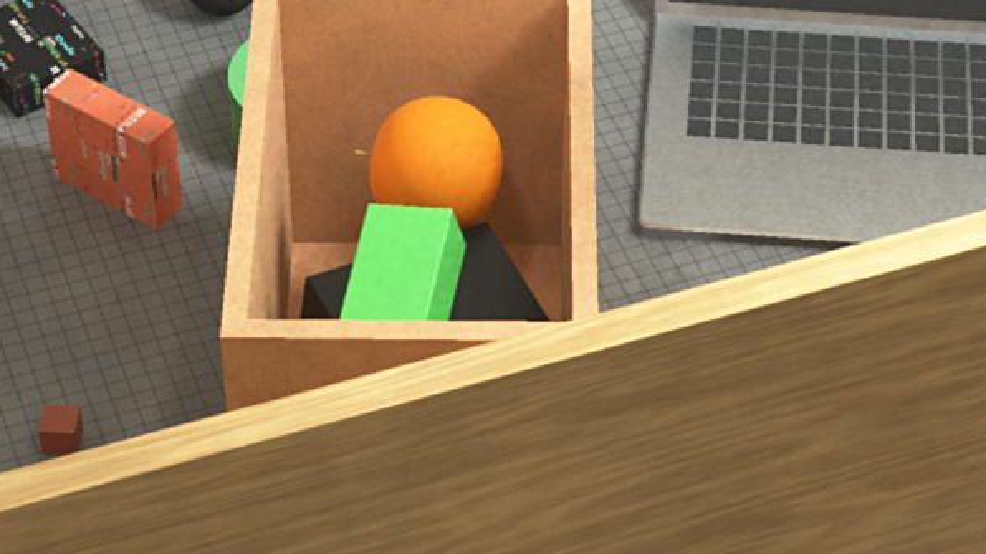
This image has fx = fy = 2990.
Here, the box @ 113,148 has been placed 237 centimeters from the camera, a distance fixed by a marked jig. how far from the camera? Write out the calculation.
Depth ≈ 237.0 cm (from the question)
No estimate is needed, so the answer is 237.0 cm.
